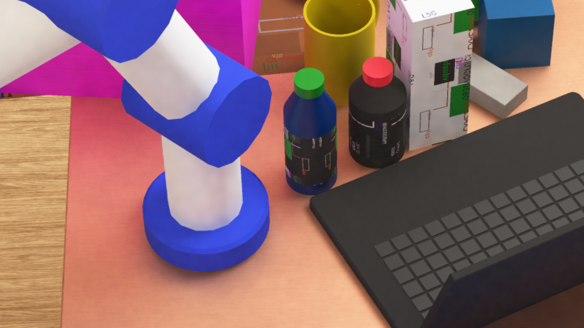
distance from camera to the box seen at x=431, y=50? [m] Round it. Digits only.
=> 2.1
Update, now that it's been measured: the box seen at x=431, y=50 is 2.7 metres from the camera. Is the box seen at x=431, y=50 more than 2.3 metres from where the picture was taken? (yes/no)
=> yes
